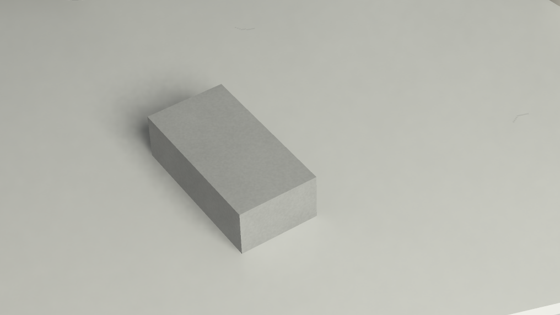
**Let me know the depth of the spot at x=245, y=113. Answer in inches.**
Close to 16 inches.

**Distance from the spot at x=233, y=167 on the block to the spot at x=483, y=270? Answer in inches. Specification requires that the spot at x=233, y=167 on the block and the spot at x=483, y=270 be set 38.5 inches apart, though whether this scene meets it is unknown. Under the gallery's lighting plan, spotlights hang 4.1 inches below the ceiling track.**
Somewhere around 2.9 inches.

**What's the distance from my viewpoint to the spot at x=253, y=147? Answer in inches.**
Its depth is about 15.6 inches.

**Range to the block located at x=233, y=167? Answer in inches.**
Maybe 15.3 inches.

